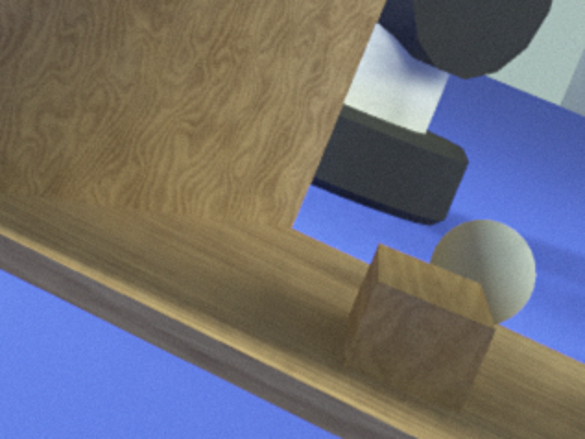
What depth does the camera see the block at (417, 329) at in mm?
Maybe 458 mm.
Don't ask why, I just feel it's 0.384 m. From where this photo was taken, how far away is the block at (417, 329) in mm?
The depth is 458 mm.
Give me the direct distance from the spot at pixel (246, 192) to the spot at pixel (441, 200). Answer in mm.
Approximately 305 mm.
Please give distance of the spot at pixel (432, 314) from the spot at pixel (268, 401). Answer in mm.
49 mm
